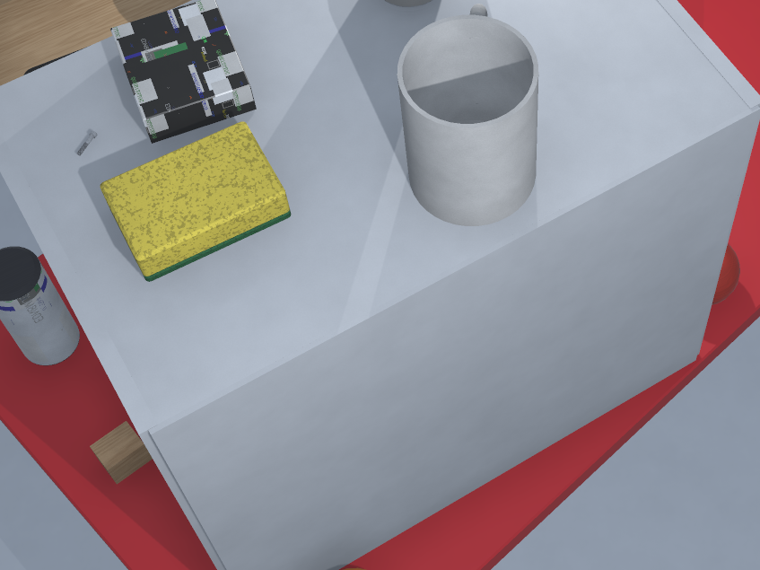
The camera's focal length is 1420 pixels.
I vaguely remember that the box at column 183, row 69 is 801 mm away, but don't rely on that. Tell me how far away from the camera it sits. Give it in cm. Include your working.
Physical span ≈ 7.2 cm
Edges: (131, 86), (235, 51)
Span in pixels = √((235 − 131)² + (86 − 51)²) = 110 px
Distance from the camera = focal length × physical span / span in pixels = 1420 × 7.2 / 110 = 92.9 cm
